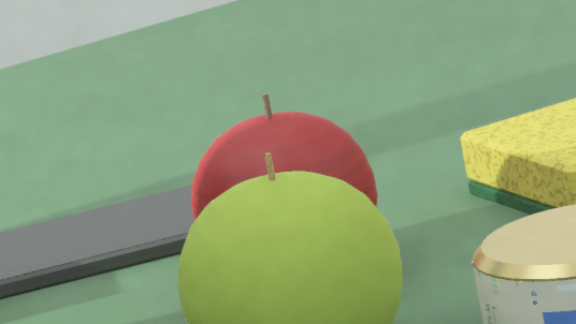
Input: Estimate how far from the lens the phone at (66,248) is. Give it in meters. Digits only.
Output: 1.91
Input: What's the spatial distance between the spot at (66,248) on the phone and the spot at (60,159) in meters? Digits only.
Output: 0.18
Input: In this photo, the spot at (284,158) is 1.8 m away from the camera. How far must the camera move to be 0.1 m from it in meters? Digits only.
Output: 1.7
